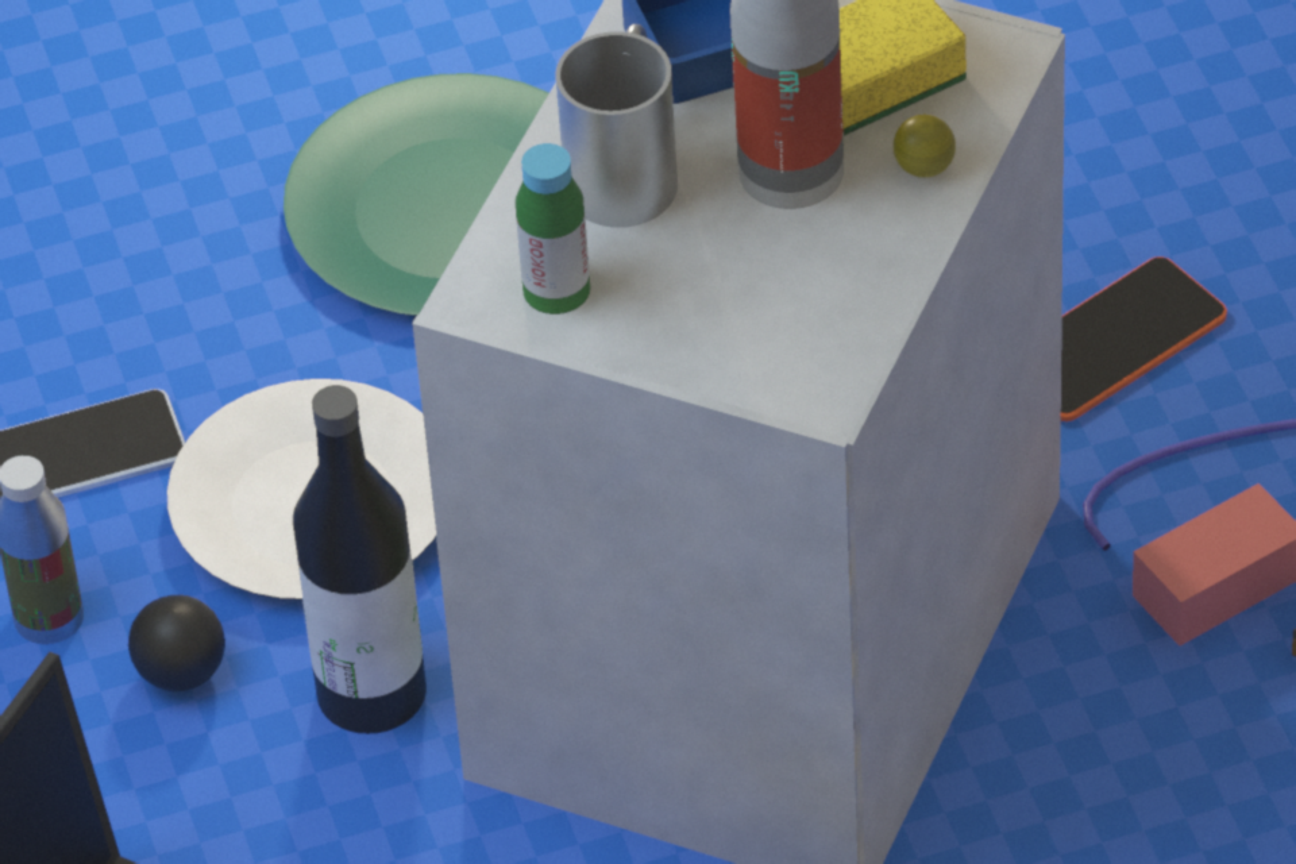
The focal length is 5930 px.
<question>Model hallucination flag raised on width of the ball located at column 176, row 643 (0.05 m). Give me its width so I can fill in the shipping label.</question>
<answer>0.07 m wide.</answer>
